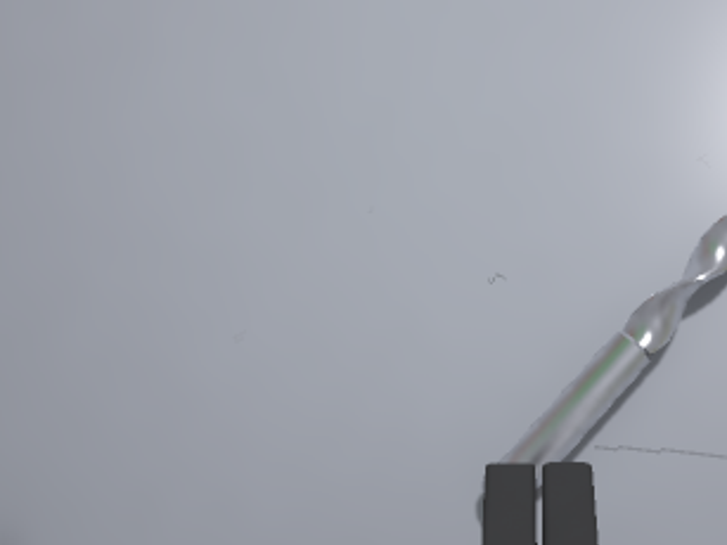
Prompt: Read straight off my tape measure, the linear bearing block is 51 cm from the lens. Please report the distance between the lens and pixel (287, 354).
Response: 24.6 cm

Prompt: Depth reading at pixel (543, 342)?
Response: 22.1 cm

